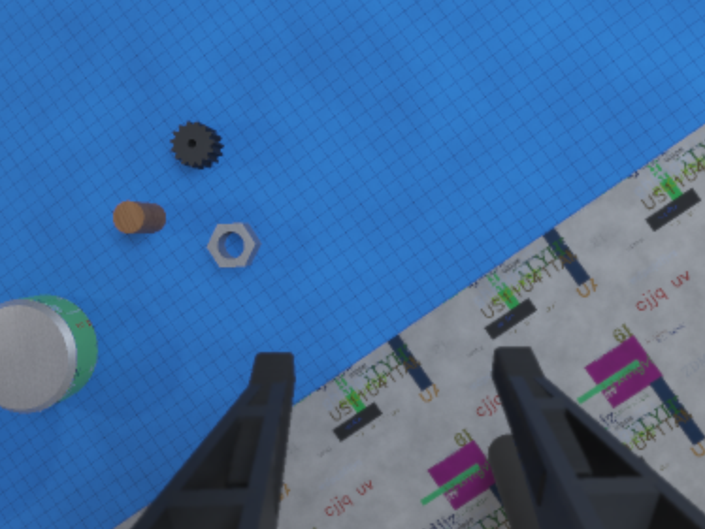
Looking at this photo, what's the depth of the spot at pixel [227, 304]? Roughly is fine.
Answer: about 42 cm
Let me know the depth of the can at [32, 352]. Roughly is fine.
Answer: about 40 cm
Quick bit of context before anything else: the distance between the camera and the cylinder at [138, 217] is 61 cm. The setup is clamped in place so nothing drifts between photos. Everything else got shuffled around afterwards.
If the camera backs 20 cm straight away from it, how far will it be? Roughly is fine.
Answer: 81 cm
